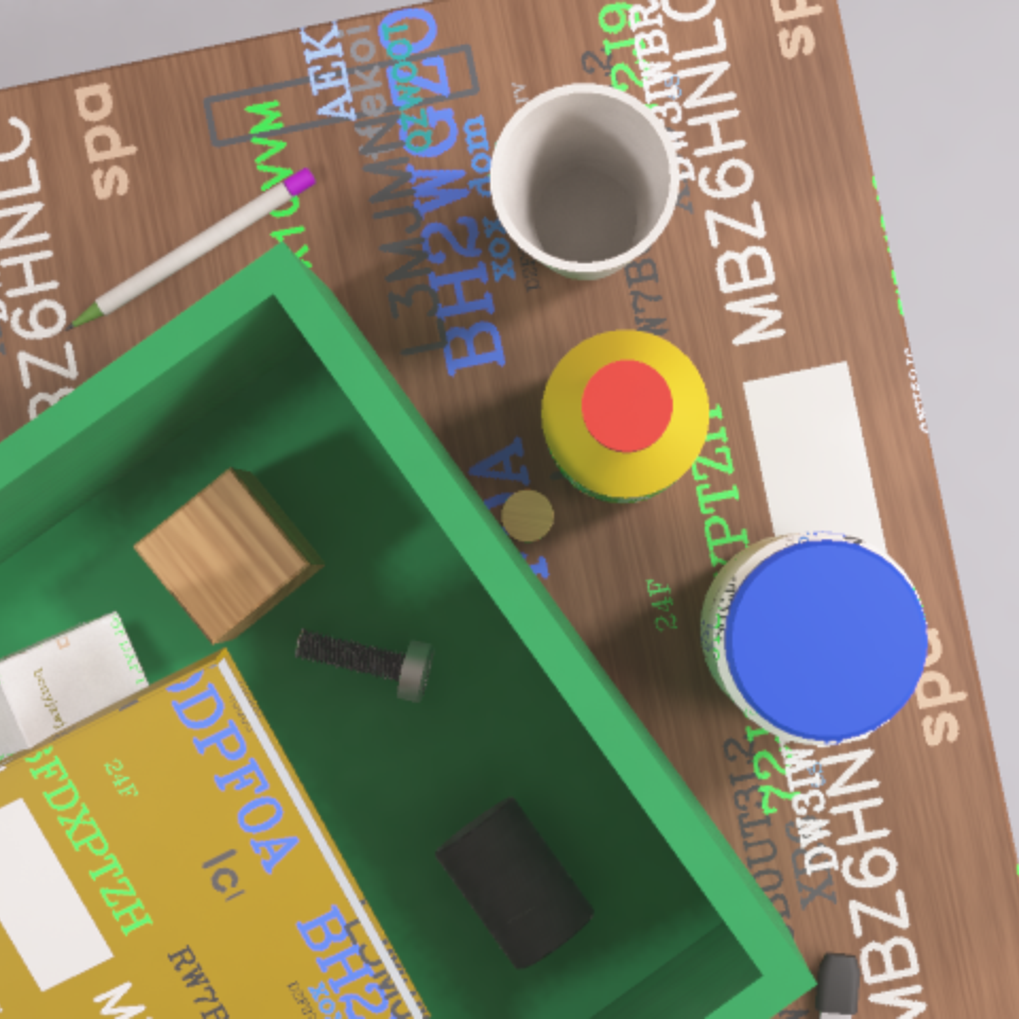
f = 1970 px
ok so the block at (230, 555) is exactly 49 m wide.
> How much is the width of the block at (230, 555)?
I think there's been a mix-up: it looks like 49 millimeters, not 49 m.
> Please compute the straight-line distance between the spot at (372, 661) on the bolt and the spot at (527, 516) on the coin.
~82 millimeters
